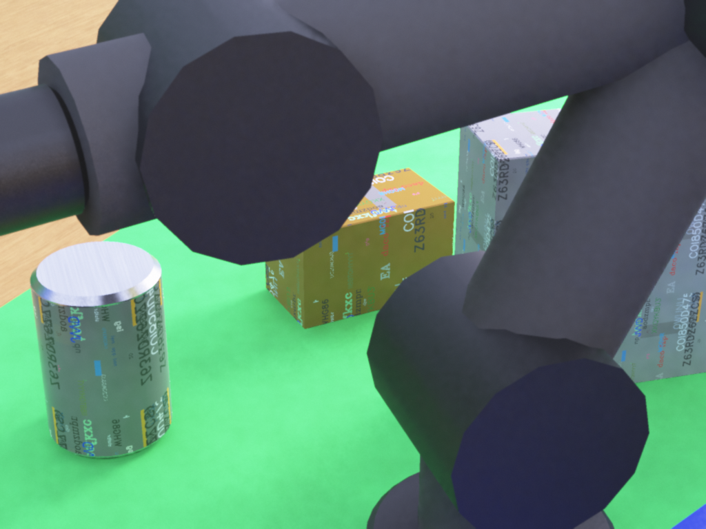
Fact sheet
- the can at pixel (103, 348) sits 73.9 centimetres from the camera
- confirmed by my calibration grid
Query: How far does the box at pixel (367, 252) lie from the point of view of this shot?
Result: approx. 90.6 centimetres
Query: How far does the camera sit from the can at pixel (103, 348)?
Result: 73.9 centimetres
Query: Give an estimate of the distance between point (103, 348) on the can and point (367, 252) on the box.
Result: approx. 23 centimetres
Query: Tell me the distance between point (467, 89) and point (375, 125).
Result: approx. 4.1 centimetres
